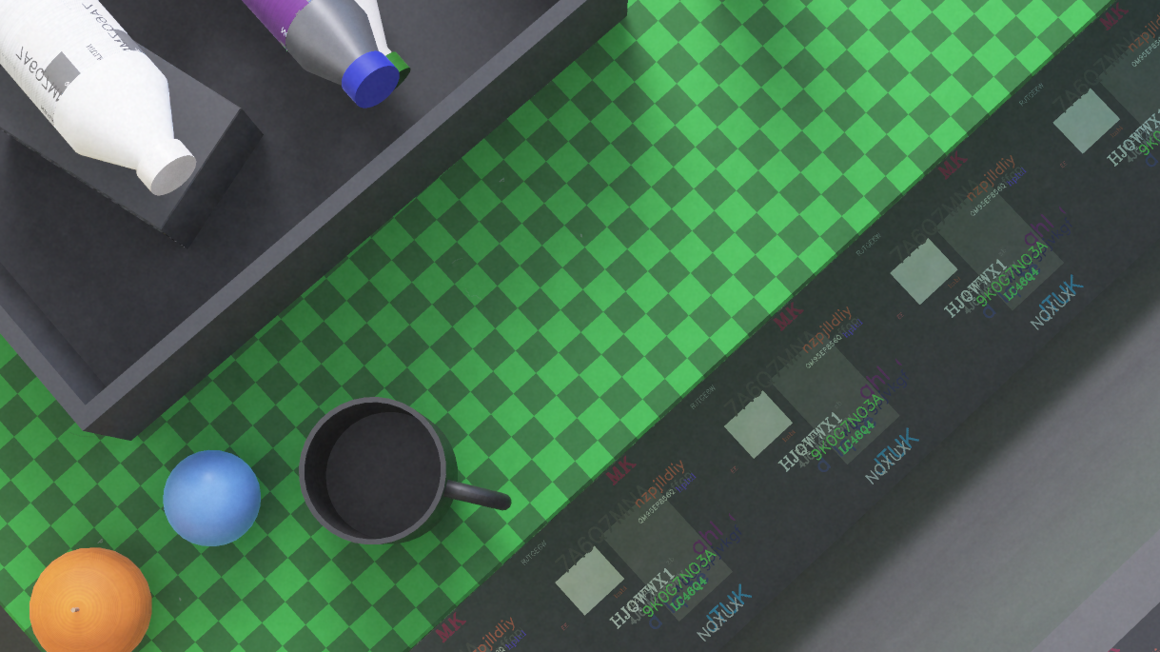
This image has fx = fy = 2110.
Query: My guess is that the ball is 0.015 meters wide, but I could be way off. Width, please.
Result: 0.055 meters
